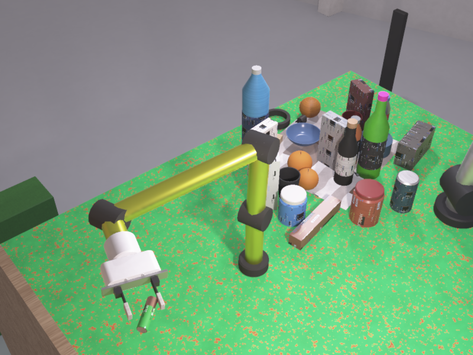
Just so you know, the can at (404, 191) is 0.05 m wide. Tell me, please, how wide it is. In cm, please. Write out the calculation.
True size = 5.0 cm (as stated)
There's nothing to calculate: the width is 5.0 cm.
